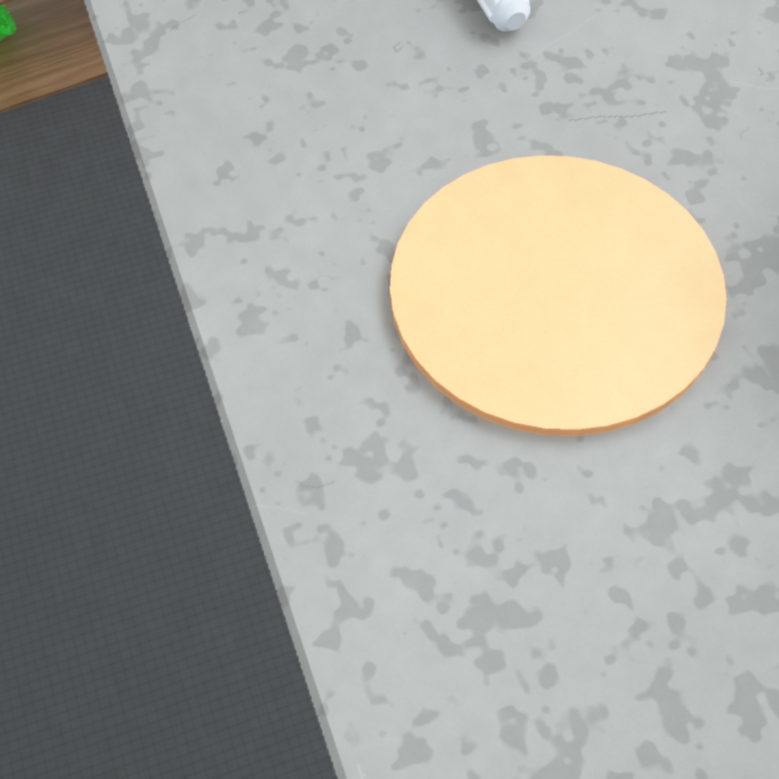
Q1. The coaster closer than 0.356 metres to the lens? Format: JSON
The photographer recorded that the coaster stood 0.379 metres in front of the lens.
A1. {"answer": false}

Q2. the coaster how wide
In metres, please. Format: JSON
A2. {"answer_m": 0.11}

